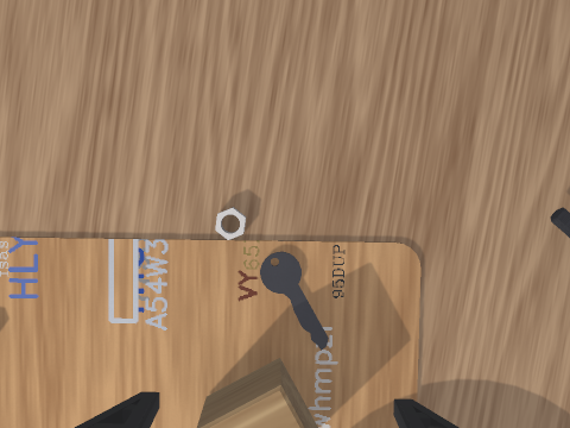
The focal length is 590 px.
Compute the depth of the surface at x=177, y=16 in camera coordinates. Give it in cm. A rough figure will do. Roughly 27cm
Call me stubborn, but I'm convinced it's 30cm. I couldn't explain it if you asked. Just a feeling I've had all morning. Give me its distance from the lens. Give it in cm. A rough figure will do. Roughly 27cm
